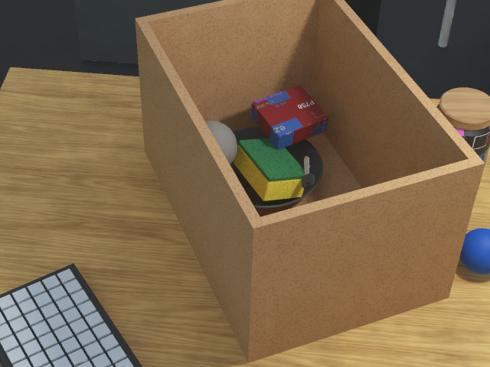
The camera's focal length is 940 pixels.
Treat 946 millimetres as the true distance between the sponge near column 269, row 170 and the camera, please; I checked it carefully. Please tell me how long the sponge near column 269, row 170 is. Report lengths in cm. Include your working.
Distance = 94.6 cm (given)
Endpoints: (247, 140), (293, 197)
Apparent size = sqrt((293 - 247)**2 + (197 - 140)**2) = 73 px
Actual size = distance * apparent size / focal length = 94.6 * 73 / 940 = 7.3 cm
